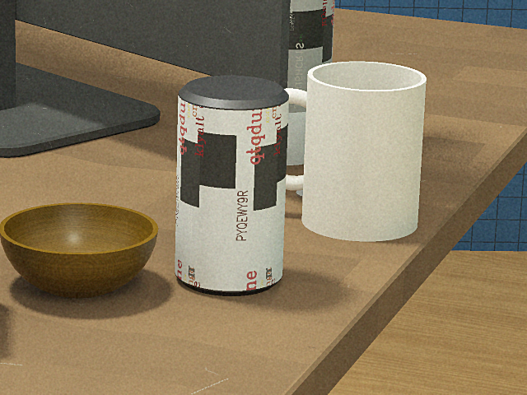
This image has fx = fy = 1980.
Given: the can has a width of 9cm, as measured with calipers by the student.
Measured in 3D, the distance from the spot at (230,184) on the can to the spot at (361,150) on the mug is 19.3cm.
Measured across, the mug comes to 10.5cm.
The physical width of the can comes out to 9cm.
